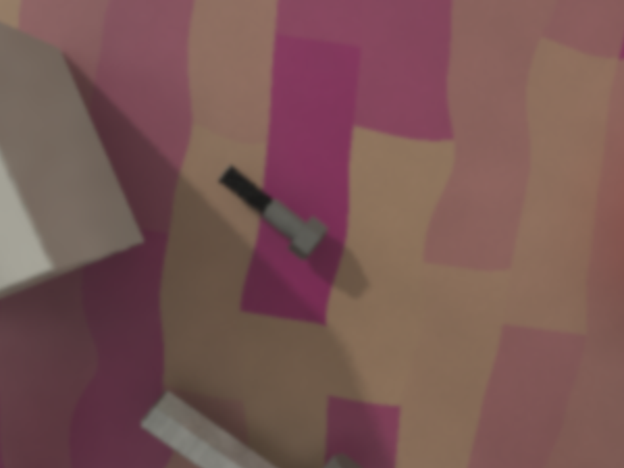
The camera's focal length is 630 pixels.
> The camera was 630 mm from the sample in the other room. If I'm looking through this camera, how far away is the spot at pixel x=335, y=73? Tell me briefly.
In camera coordinates, the spot at pixel x=335, y=73 has a depth of 110 mm.
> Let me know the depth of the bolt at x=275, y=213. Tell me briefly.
The bolt at x=275, y=213 is at a depth of 107 mm.
